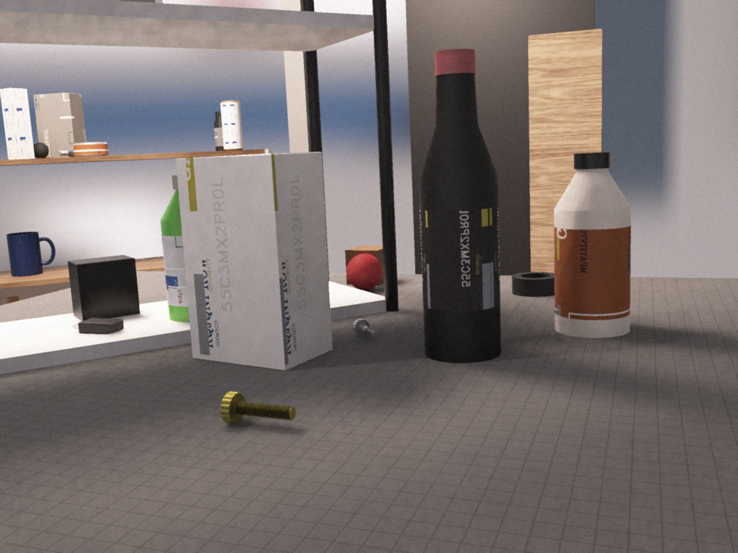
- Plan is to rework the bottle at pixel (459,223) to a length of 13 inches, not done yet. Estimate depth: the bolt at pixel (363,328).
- Roughly 25.9 inches.
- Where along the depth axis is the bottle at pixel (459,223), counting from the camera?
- Roughly 21.7 inches.
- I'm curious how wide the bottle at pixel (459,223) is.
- Roughly 2.3 inches.
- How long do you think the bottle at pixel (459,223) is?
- Roughly 9.1 inches.
